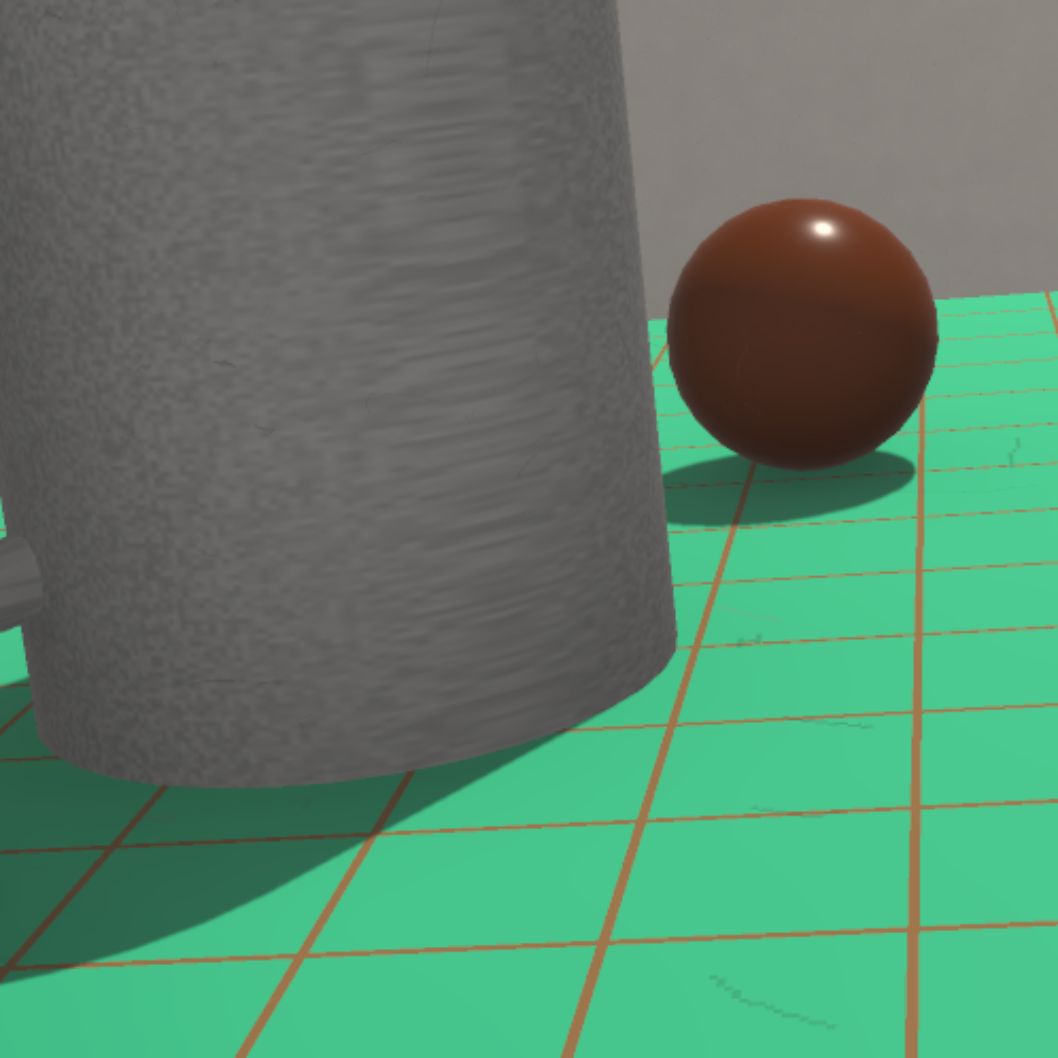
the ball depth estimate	34cm.
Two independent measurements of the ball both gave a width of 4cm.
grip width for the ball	4cm.
